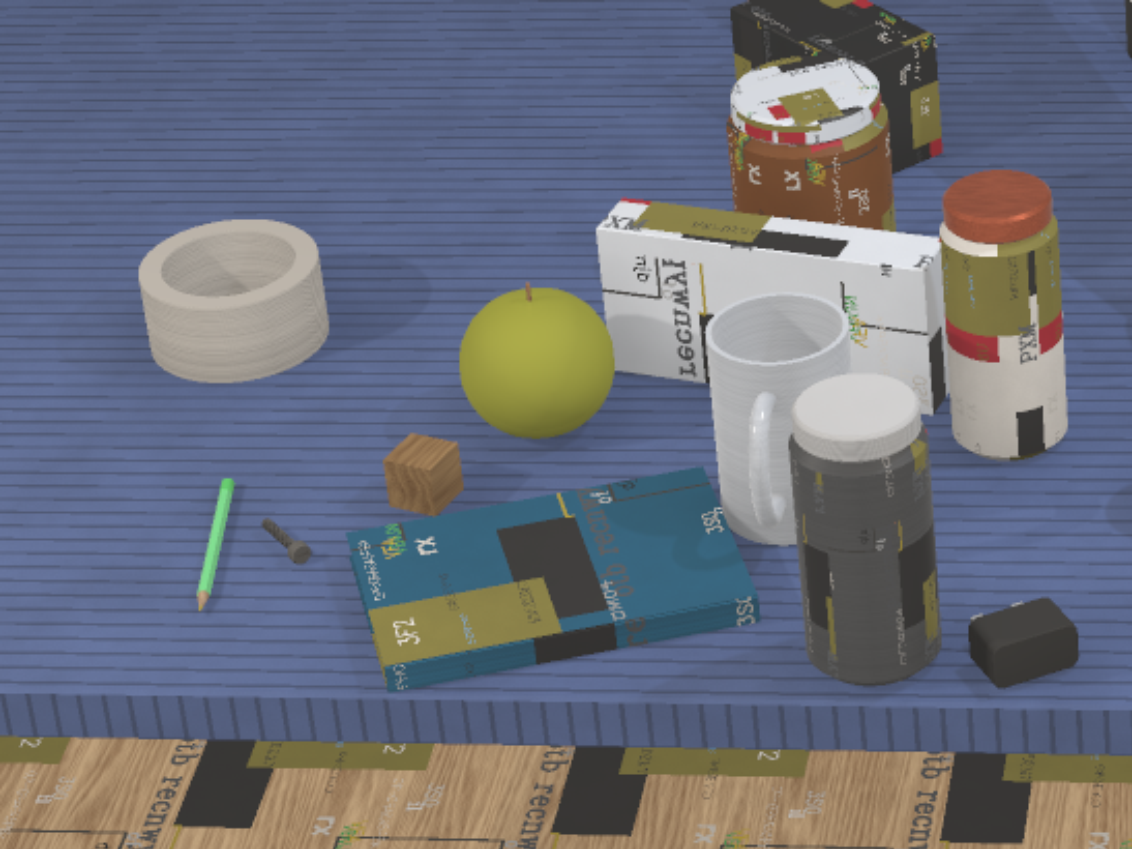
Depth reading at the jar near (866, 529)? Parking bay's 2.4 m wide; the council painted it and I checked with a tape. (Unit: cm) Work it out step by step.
True size ≈ 6.6 cm
Edge pixels: (797, 534), (933, 524)
Size in the image = sqrt((933 - 797)^2 + (534 - 524)^2) = 136 px
Focal length ≈ 4580 px
Depth = focal length * true size / size in the image = 4580 * 6.6 / 136 = 222.3 cm
